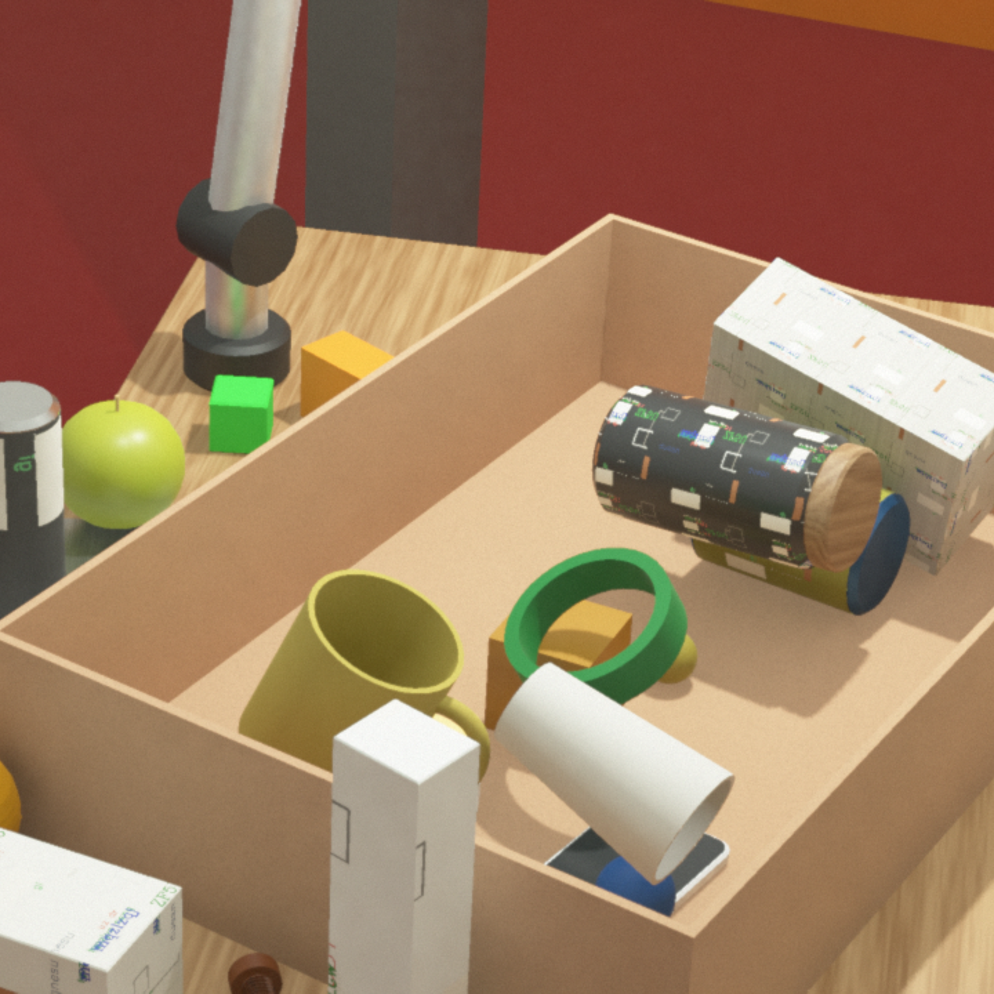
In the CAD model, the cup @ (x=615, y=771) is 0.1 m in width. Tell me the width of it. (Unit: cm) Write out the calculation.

Actual span ≈ 10.0 cm (your figure)
No estimate is needed, so the answer is 10.0 cm.
